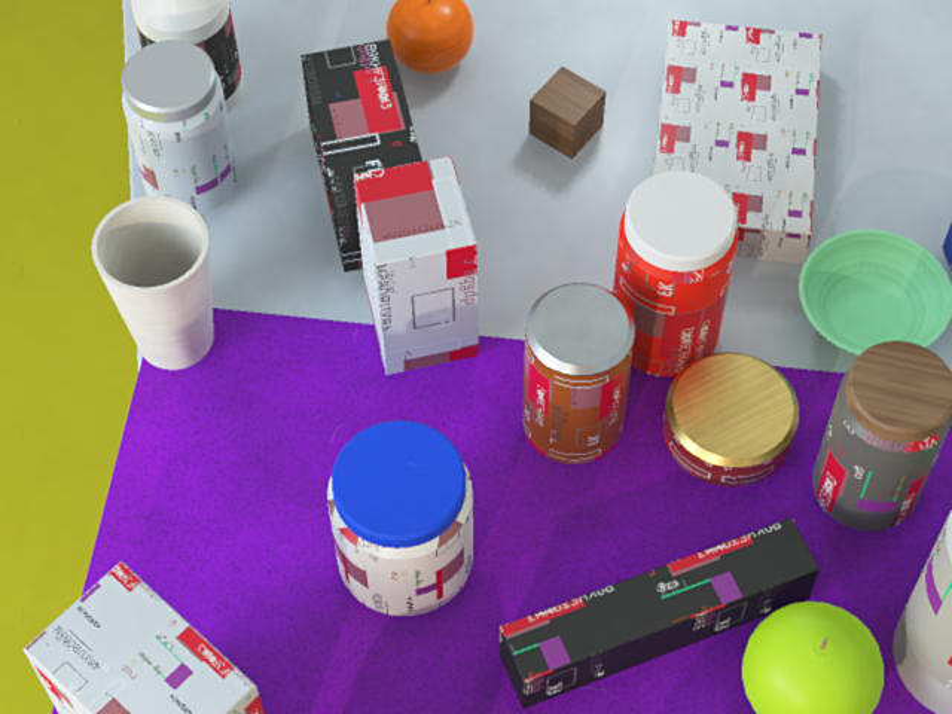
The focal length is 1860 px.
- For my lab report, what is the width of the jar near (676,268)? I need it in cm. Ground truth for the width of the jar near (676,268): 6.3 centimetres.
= 6.3
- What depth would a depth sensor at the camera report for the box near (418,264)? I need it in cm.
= 102.4
